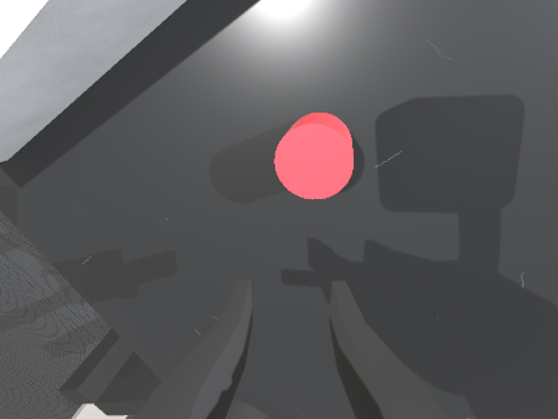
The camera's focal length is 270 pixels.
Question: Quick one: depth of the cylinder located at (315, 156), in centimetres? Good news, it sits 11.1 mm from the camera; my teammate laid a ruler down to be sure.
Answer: I think there's been a mix-up: it looks like 11.1 cm, not 11.1 mm.

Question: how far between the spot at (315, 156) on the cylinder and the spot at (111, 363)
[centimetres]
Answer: 133.6 cm.

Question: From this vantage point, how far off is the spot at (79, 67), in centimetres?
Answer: 12.1 cm.

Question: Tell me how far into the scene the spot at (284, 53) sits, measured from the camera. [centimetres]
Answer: 11.9 cm.

